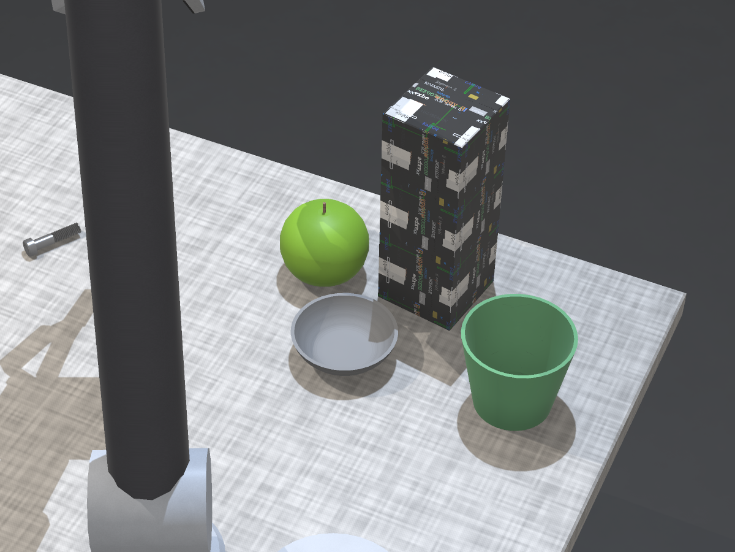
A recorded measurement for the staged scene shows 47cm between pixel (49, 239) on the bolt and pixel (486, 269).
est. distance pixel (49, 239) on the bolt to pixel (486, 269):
47cm
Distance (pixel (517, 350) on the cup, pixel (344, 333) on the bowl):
18.1cm
